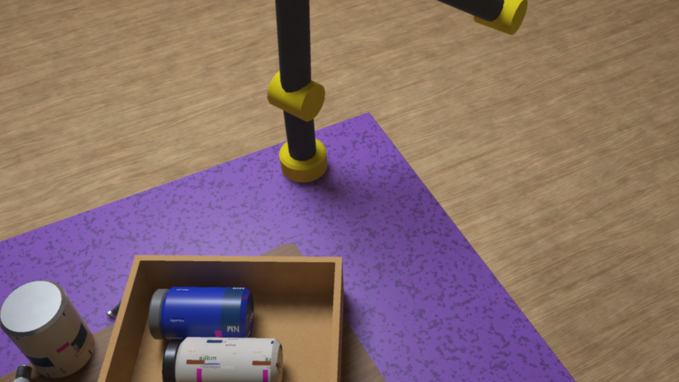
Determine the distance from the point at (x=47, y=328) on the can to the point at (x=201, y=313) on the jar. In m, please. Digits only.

0.167

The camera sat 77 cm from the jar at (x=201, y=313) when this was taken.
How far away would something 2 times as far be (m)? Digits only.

1.54

